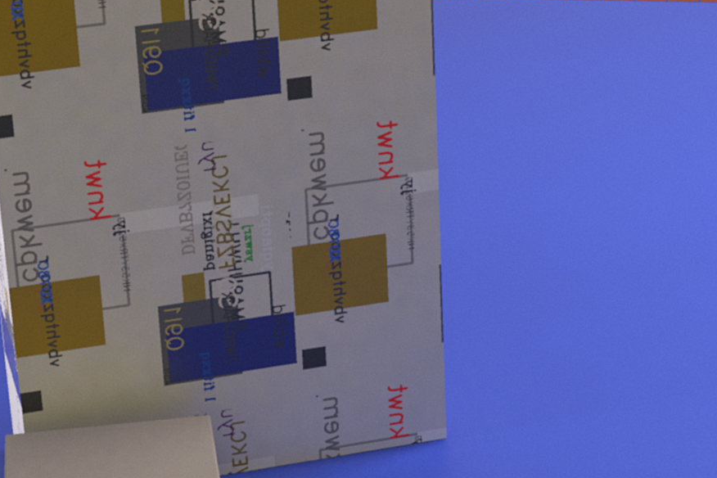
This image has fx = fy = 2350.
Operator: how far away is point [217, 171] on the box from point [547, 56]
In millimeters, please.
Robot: 568
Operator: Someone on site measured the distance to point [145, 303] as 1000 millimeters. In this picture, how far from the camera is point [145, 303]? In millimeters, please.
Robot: 1000
